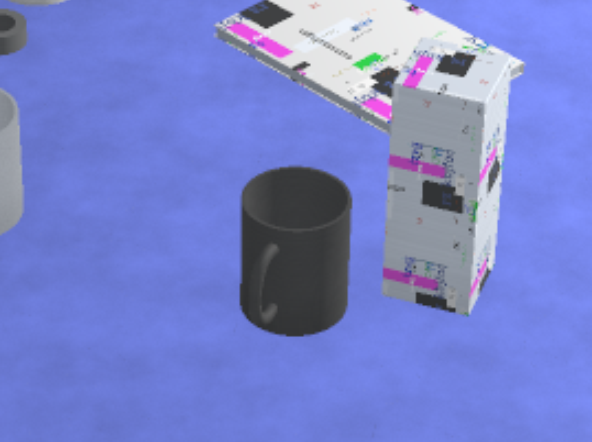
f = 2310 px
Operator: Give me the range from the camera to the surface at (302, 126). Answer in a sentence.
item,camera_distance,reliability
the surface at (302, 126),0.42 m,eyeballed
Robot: The surface at (302, 126) is at a depth of 2.03 m.
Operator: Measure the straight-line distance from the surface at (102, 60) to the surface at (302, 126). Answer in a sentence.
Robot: As the crow flies, the surface at (102, 60) to the surface at (302, 126) is 0.21 m.
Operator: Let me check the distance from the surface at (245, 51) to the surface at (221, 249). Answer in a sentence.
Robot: The distance from the surface at (245, 51) to the surface at (221, 249) is 0.3 m.
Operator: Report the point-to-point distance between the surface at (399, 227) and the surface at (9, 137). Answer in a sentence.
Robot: The segment joining the surface at (399, 227) and the surface at (9, 137) has a length of 0.32 m.
